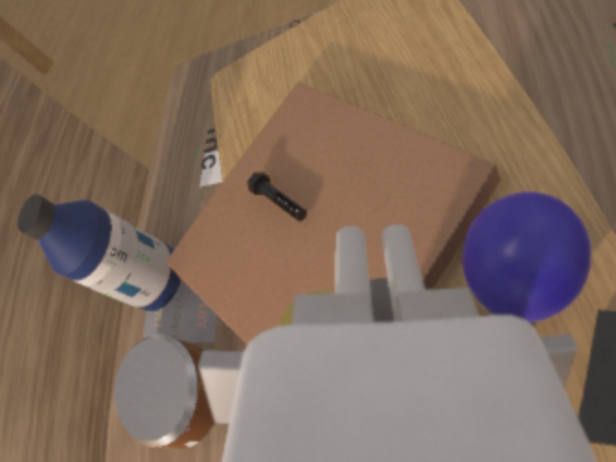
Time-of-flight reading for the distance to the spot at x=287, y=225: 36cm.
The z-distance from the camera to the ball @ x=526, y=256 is 22cm.
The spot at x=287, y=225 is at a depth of 36cm.
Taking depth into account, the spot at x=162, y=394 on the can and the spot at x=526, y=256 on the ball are 26cm apart.
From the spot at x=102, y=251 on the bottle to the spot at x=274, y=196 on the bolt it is 13cm.
